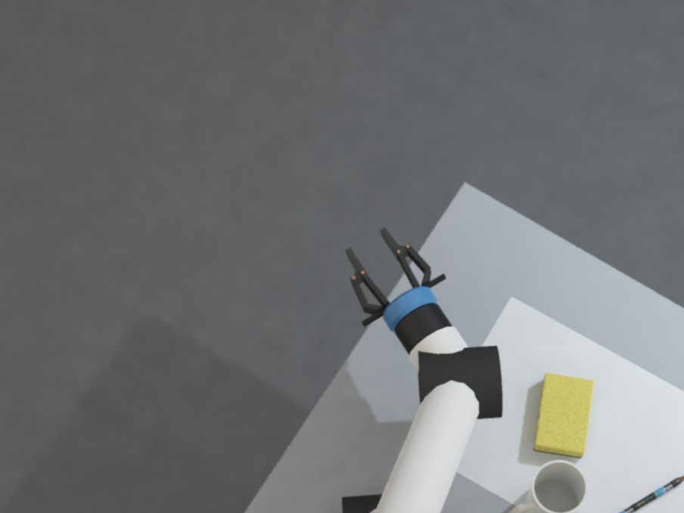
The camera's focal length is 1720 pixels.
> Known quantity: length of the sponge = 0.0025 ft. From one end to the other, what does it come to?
0.0025 ft can't be right. It looks like about 0.4 ft.
